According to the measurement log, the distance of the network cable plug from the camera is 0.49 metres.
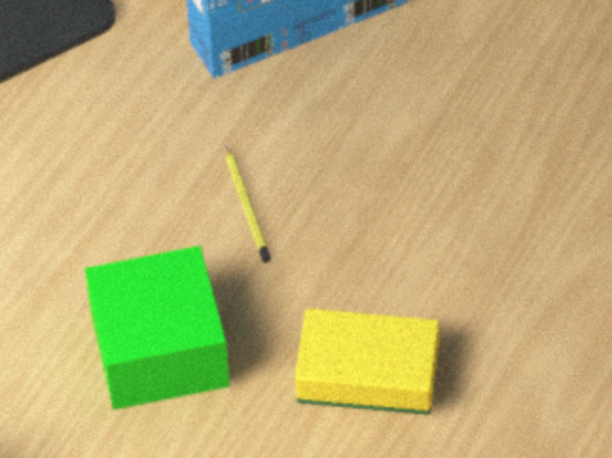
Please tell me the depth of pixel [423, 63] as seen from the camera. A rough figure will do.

Pixel [423, 63] sits about 2.8 metres away.

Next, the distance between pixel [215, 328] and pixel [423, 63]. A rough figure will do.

~0.4 metres

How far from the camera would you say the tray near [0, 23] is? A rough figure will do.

2.8 metres or so.

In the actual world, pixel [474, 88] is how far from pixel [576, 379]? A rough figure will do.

Looks like 0.3 metres.

